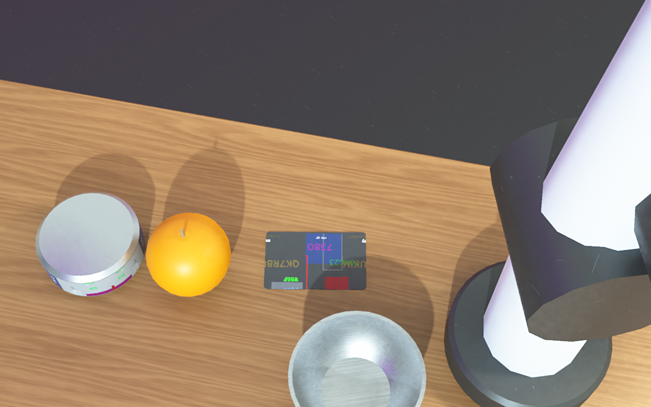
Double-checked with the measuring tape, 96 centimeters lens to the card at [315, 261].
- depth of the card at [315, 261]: 96 centimeters
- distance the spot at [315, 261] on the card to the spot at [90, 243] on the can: 24.2 centimeters
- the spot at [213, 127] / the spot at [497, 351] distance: 43.5 centimeters
